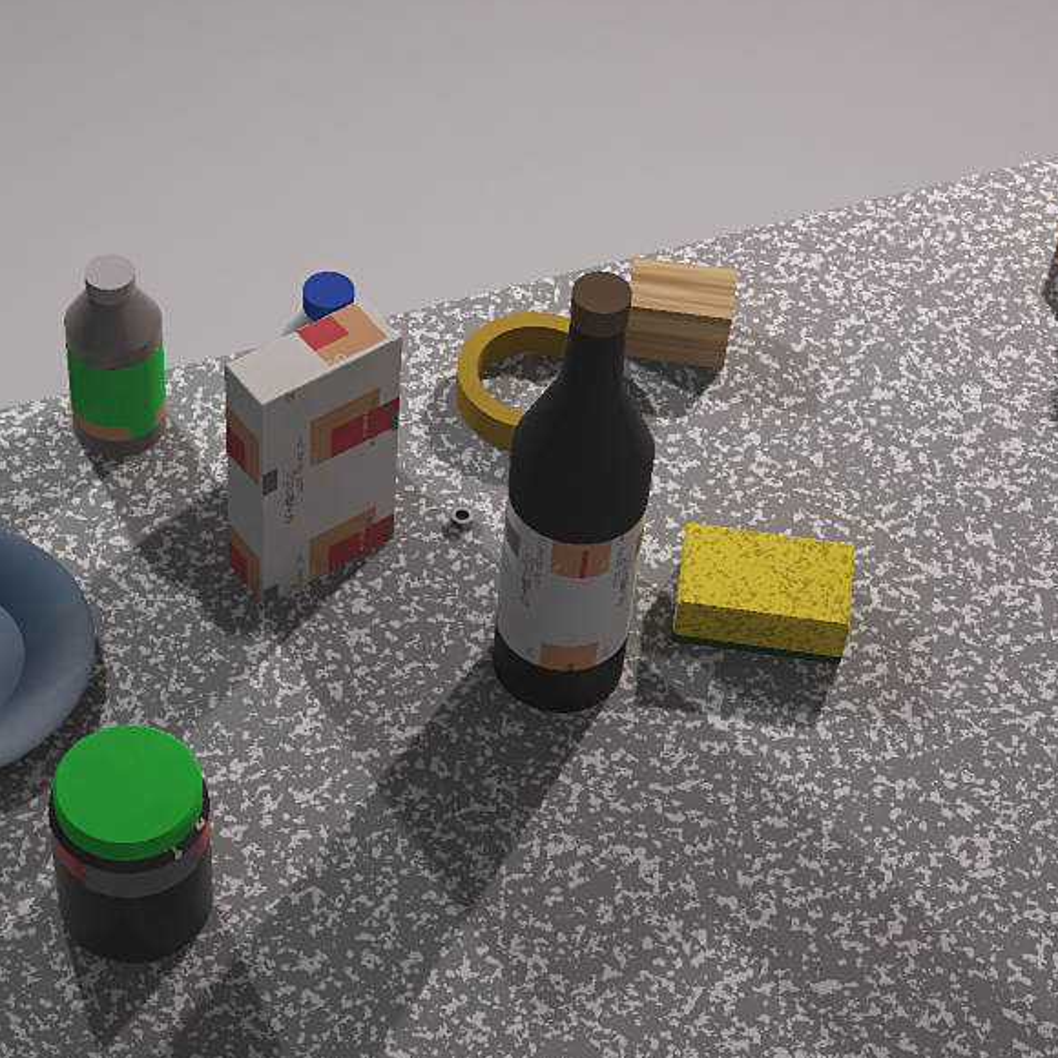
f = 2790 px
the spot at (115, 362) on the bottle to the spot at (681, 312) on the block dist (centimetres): 36
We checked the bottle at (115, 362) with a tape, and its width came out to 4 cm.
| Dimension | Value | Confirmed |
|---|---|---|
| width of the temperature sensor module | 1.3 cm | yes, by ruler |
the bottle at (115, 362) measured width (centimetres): 4
